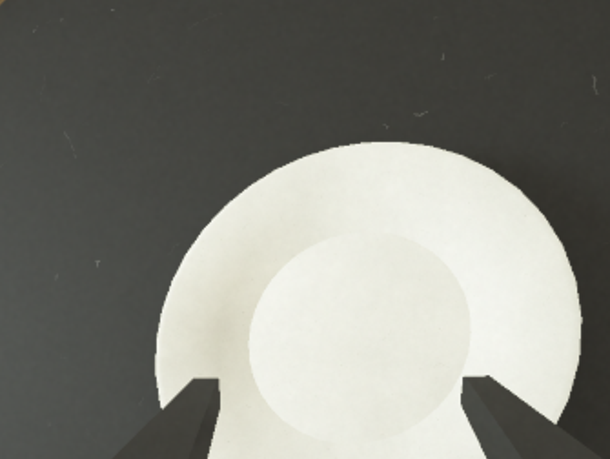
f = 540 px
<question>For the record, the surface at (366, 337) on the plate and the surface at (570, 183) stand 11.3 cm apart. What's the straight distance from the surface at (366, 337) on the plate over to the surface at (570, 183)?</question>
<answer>I get 11.3 cm.</answer>
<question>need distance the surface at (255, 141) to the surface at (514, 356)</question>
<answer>18.7 cm</answer>
